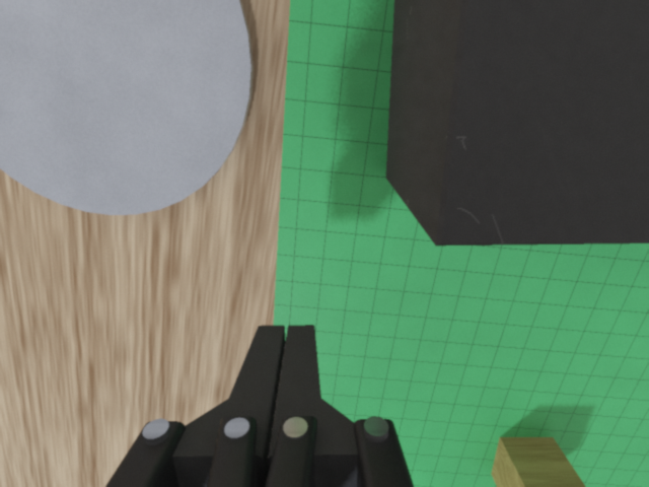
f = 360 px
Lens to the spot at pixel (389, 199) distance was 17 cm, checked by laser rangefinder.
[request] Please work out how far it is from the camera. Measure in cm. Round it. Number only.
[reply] 17
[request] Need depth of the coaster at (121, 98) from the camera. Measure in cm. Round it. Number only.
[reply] 15
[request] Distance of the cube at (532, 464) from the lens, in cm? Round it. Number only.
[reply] 21
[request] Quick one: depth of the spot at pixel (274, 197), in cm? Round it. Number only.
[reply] 17
